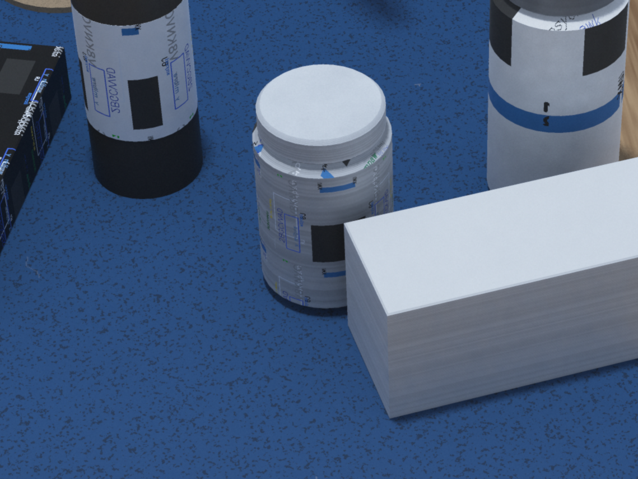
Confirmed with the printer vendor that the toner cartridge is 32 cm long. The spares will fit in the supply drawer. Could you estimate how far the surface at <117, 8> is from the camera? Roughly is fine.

110 cm

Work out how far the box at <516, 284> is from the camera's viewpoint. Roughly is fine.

102 cm

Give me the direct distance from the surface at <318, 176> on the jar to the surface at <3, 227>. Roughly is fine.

20 cm

